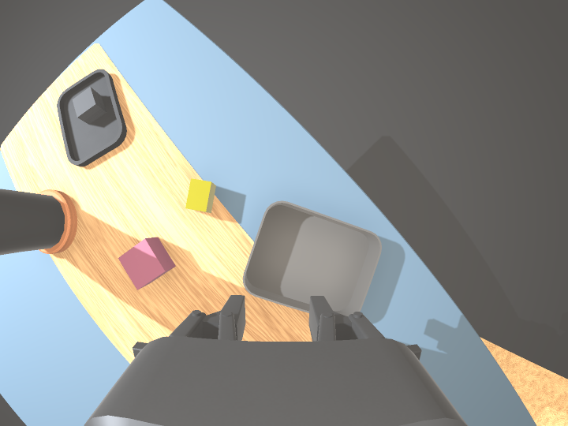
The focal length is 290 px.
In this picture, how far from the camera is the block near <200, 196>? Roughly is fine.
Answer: 31 centimeters
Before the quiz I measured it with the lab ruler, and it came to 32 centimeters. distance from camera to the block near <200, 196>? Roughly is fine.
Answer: 32 centimeters
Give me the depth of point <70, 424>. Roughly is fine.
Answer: 32 centimeters
